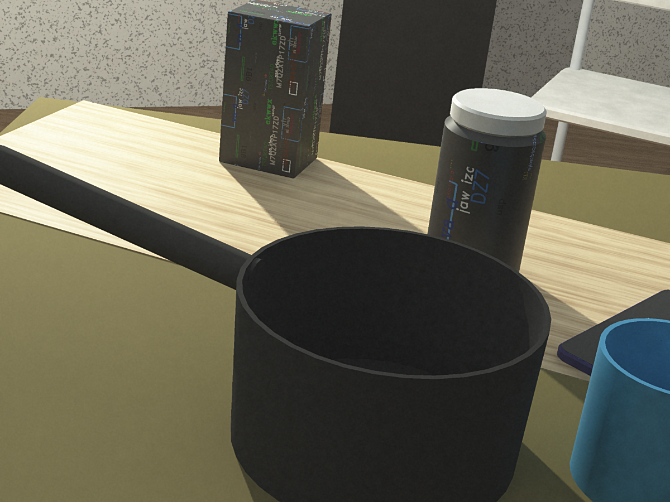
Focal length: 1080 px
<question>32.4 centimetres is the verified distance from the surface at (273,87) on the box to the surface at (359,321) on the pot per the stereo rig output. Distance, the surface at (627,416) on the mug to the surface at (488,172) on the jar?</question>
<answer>Straight line: 24.4 centimetres.</answer>
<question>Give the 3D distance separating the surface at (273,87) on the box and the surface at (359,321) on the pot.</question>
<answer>32.4 centimetres</answer>
